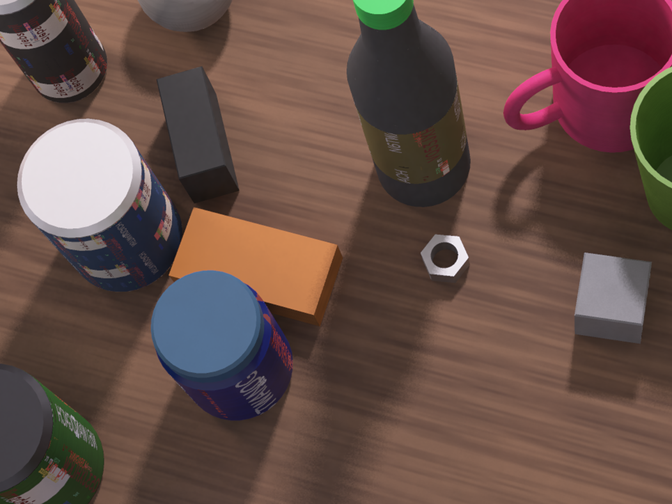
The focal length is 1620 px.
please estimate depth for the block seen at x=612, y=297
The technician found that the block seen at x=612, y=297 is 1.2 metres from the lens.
1.2 metres
